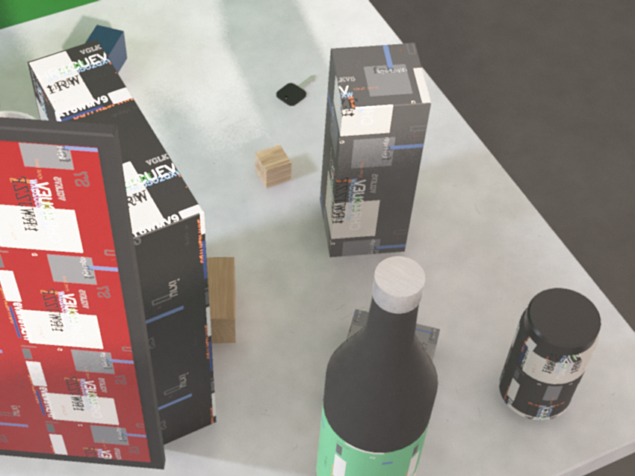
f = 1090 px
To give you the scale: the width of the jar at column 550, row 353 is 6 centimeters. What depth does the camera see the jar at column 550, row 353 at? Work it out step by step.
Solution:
Actual size ≈ 6.0 cm, as given
Endpoints: (514, 337), (585, 370)
Size in the image = √((585 - 514)² + (370 - 337)²) = 78 px
Distance = focal length · actual size / size in the image = 1090 · 6.0 / 78 = 83.8 cm
